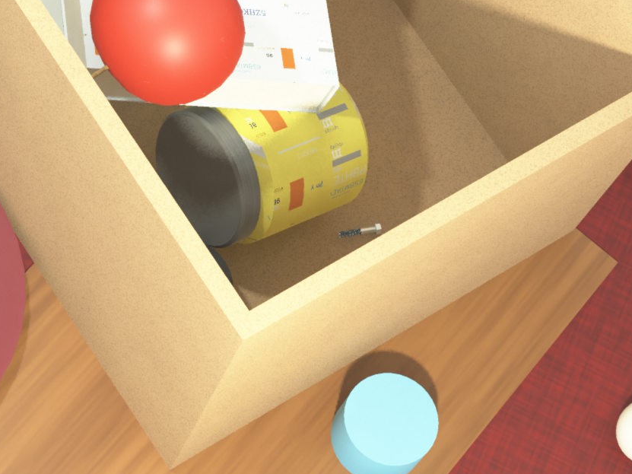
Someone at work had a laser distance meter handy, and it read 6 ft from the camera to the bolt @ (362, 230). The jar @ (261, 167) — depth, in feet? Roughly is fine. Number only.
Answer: 6
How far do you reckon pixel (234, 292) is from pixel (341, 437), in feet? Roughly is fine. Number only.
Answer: 1
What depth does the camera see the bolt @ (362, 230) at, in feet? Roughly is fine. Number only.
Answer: 6
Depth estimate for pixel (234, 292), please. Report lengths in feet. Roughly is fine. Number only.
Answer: 5
